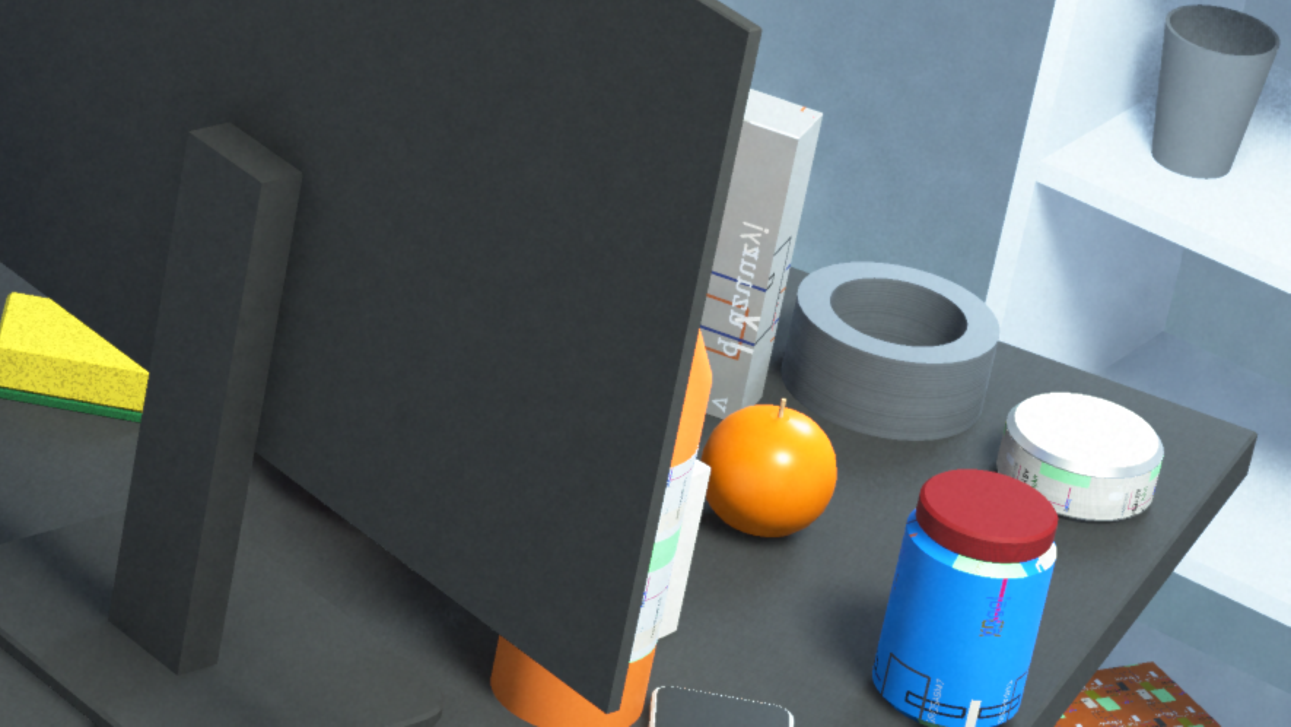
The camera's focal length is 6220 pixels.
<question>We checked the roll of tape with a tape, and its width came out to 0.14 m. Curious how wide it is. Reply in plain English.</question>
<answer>The answer is 0.14 m.</answer>
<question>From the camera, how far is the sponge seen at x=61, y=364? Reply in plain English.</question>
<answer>The camera is 4.09 m from the sponge seen at x=61, y=364.</answer>
